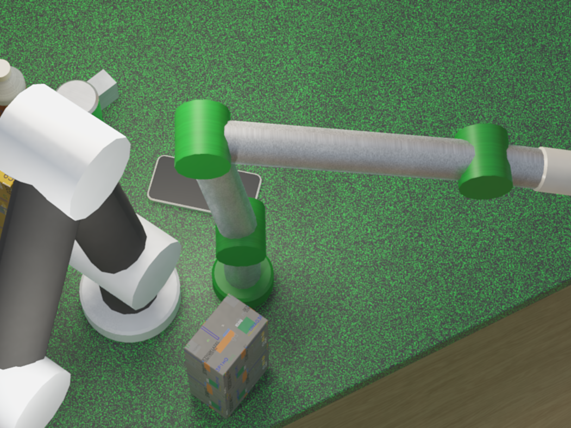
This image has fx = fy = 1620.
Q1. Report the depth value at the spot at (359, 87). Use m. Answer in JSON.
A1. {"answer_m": 2.46}

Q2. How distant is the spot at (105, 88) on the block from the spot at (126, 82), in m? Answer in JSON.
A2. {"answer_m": 0.06}

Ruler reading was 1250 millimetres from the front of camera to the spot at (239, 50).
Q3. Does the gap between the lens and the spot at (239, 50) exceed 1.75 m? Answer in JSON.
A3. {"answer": false}

